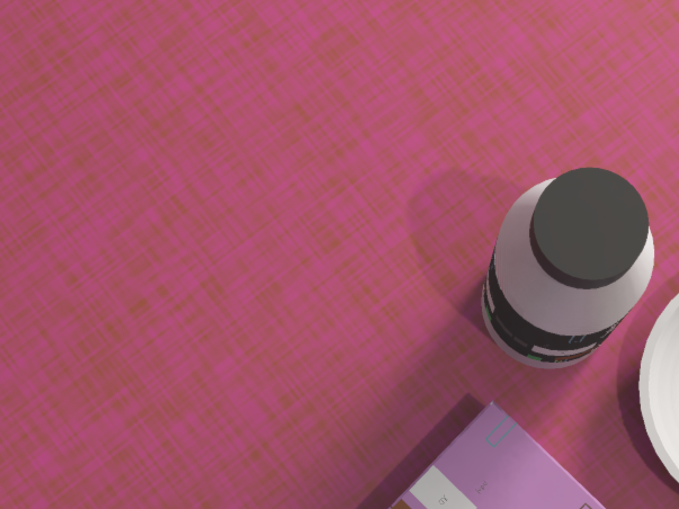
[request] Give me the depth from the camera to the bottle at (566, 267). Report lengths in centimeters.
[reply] 40 centimetres
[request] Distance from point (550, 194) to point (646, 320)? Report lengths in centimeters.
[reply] 12.3 centimetres
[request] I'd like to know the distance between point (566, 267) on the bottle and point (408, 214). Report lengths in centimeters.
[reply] 12.8 centimetres
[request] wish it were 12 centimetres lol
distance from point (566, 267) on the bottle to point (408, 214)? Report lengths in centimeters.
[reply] 12.8 centimetres
